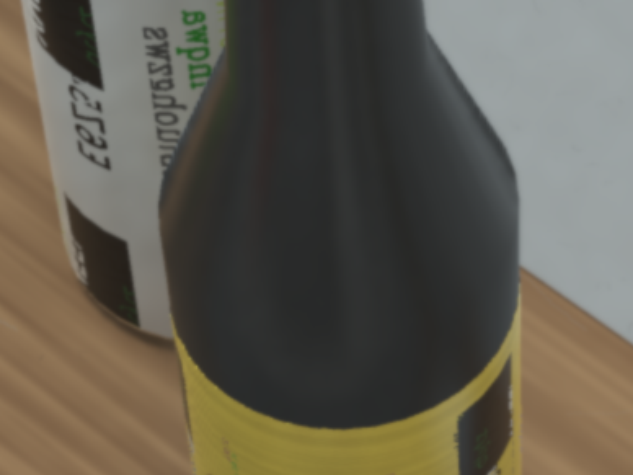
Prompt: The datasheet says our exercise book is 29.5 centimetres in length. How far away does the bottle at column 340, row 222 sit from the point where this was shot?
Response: Approx. 55.7 centimetres.

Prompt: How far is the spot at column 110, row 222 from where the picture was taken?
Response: Approx. 71.1 centimetres.

